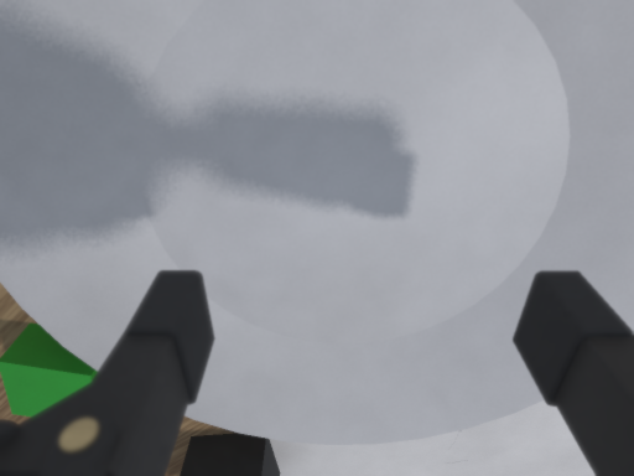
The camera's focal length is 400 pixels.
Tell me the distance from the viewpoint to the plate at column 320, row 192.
It's about 13.1 cm away.
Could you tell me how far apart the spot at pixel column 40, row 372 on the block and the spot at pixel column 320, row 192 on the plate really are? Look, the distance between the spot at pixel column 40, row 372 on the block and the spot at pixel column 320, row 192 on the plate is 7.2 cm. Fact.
I get 7.2 cm.
